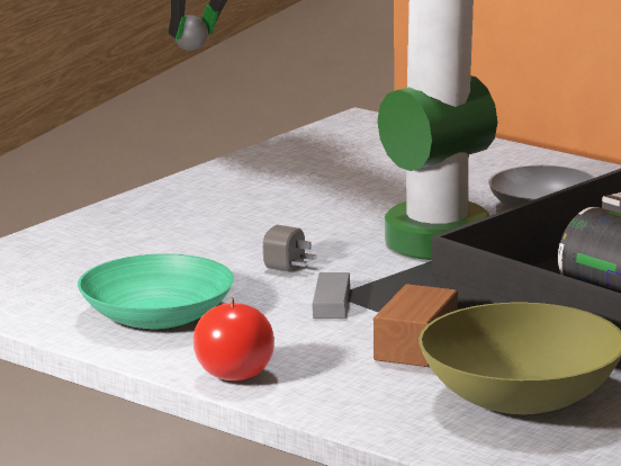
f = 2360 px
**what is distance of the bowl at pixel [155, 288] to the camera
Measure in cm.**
247 cm

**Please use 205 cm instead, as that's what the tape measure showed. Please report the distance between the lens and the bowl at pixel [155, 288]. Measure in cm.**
205 cm

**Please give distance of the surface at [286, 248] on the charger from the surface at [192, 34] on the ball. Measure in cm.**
38 cm

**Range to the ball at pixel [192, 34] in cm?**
239 cm

